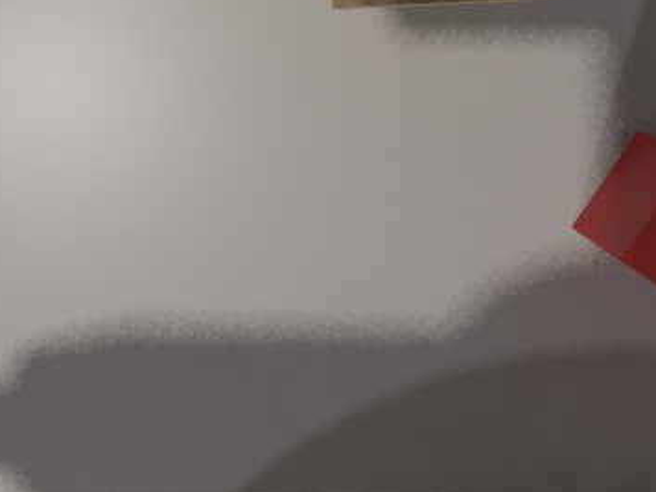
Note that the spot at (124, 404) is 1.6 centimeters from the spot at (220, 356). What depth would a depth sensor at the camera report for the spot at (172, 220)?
around 14.7 centimeters
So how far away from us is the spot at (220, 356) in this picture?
around 15.2 centimeters
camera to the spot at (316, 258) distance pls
around 15 centimeters
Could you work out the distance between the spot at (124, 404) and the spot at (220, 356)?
1.6 centimeters
